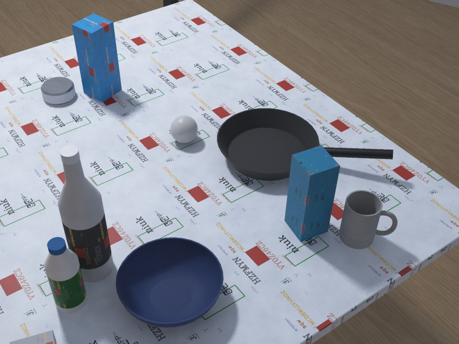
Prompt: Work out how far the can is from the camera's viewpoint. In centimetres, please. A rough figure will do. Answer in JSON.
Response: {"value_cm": 157}

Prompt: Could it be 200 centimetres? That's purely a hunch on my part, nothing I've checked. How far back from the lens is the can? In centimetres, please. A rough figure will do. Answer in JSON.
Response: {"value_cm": 157}

